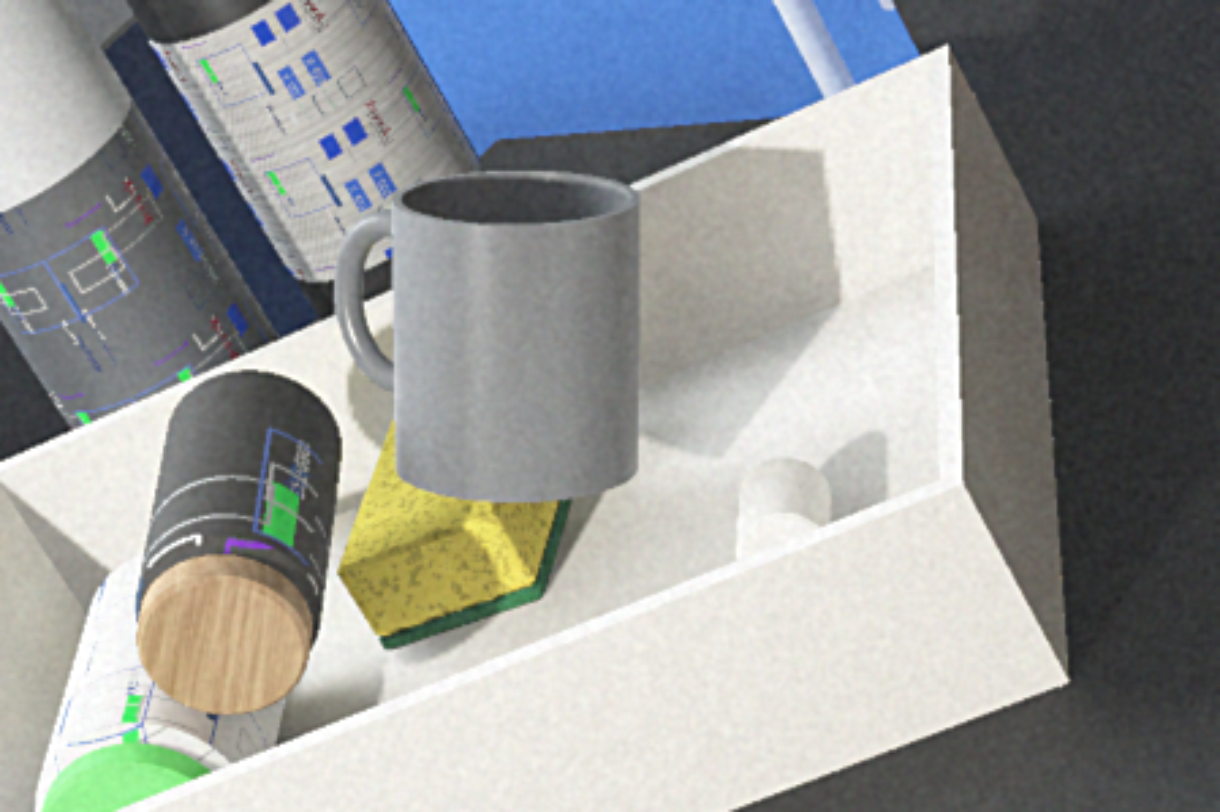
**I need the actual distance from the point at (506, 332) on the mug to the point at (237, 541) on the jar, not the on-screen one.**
0.11 m

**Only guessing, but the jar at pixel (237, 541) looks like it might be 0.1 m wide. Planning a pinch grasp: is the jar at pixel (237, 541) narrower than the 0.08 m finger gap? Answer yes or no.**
yes

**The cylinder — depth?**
1.33 m

